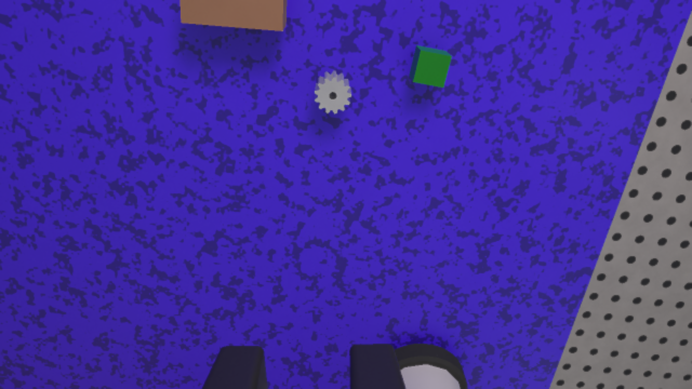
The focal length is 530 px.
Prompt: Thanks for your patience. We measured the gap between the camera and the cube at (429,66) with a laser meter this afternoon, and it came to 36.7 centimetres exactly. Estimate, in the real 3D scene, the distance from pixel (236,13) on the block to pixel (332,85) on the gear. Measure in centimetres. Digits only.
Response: 7.9

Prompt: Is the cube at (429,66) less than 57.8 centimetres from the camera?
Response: Yes

